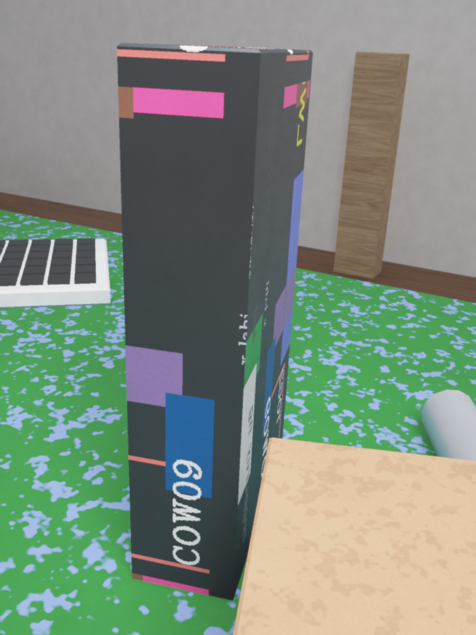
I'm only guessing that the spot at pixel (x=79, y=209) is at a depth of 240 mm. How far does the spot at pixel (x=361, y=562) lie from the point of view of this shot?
139 mm
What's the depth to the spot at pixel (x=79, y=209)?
3638 mm
